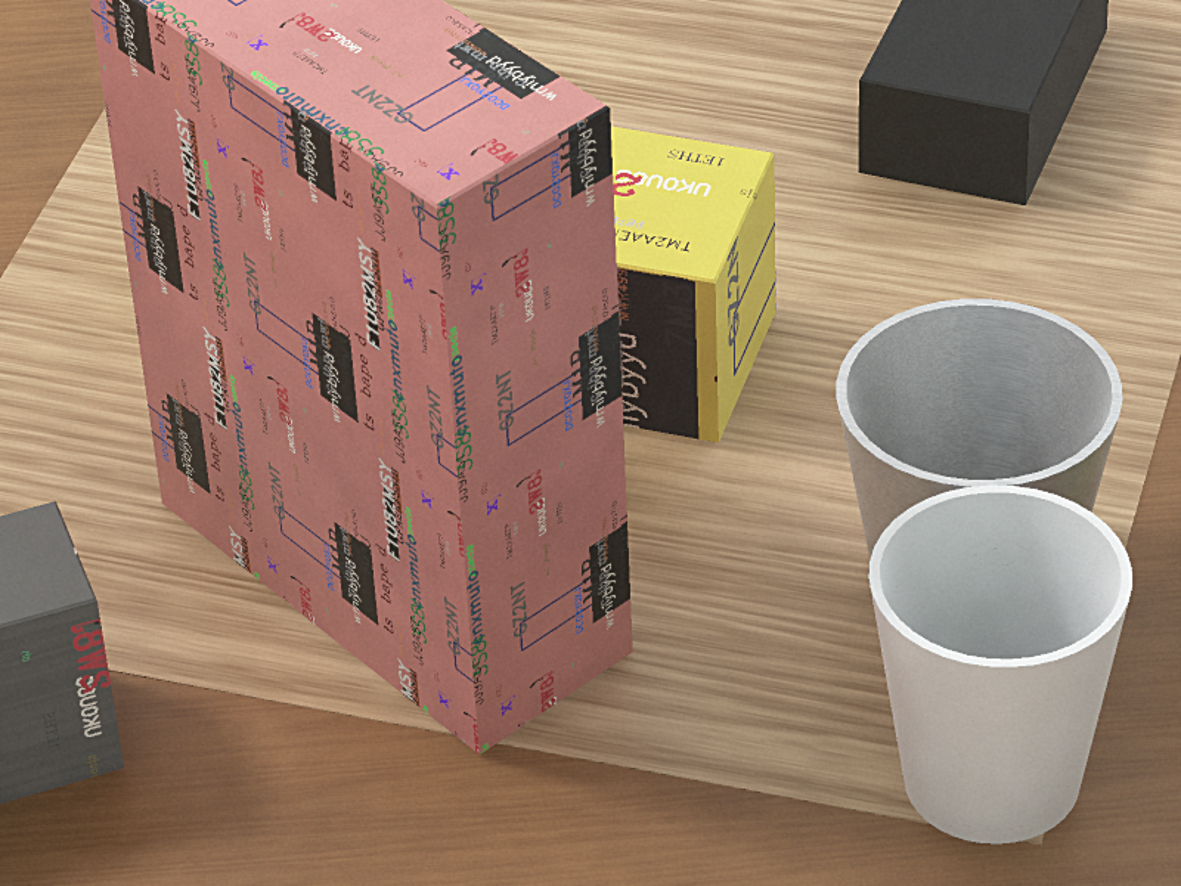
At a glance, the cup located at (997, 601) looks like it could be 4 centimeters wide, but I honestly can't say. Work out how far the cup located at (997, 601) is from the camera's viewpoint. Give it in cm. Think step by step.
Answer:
Real span ≈ 6.7 cm
Edges: (878, 633), (1104, 691)
Span in the image = sqrt((1104 - 878)^2 + (691 - 633)^2) = 233 px
Focal length ≈ 4160 px
Depth = focal length * real span / span in the image = 4160 * 6.7 / 233 = 119.6 cm
